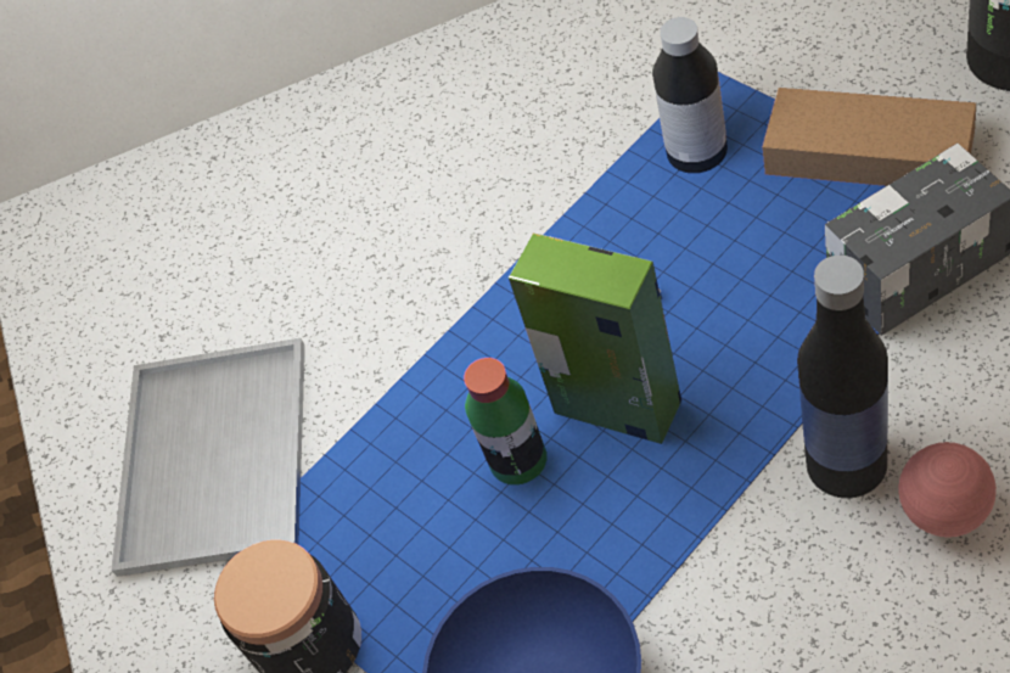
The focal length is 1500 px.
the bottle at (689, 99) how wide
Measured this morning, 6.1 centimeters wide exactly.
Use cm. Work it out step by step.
True span = 6.1 cm (from the question)
So the width is 6.1 cm.
